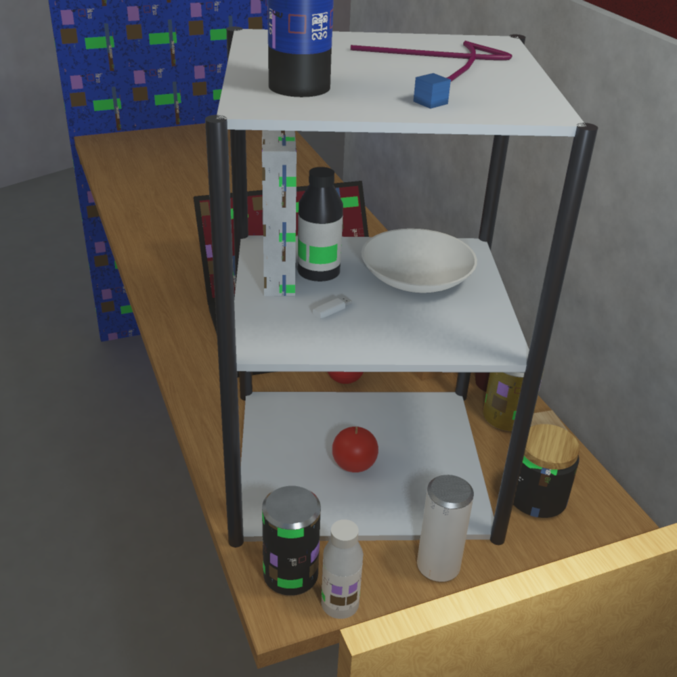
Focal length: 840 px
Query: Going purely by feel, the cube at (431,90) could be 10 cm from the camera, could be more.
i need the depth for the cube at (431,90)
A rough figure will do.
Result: 76 cm
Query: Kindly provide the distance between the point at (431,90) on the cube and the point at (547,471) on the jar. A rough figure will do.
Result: 52 cm
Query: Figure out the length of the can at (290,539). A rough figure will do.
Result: 13 cm
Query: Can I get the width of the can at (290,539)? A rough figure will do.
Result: 6 cm
